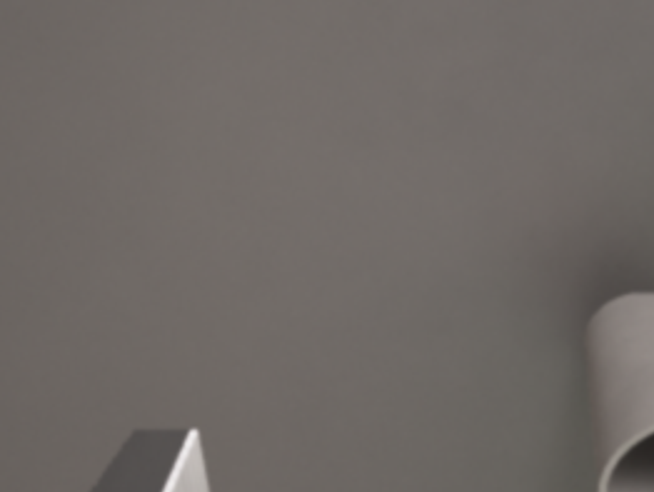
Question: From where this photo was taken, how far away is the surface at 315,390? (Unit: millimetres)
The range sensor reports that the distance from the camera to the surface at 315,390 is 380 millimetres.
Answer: 380 millimetres

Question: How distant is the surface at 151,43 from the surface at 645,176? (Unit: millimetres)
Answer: 212 millimetres

